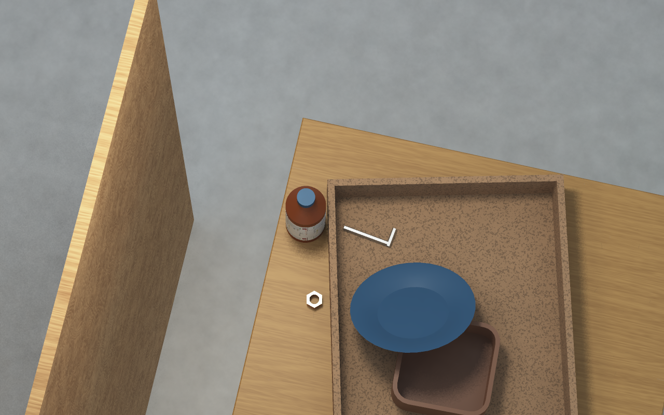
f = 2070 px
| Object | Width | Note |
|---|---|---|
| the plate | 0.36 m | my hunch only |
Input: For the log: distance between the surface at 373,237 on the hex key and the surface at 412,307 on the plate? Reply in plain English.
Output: I'd say 0.16 m.
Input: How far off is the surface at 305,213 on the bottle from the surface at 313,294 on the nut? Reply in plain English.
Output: About 0.16 m, straight-line.
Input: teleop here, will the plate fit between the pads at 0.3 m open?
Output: Yes.
